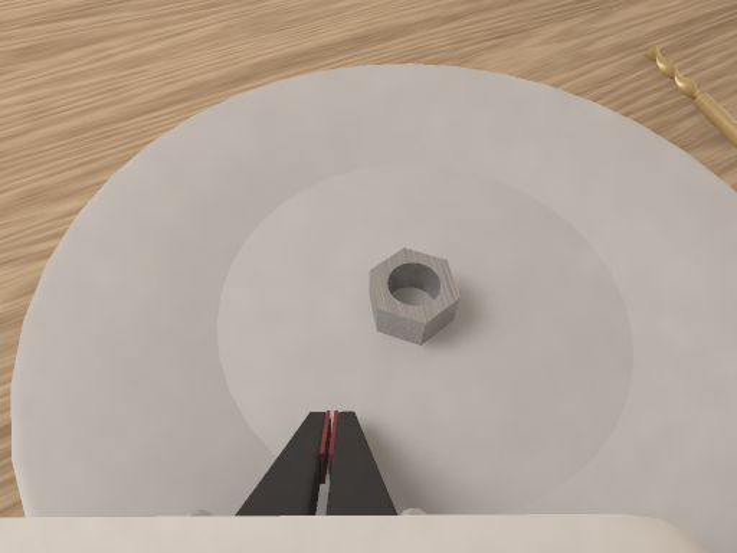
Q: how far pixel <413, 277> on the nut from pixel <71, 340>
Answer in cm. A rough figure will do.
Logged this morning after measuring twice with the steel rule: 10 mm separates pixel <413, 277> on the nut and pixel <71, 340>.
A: It looks closer to 10 centimeters, so I'd double-check that 10 mm.
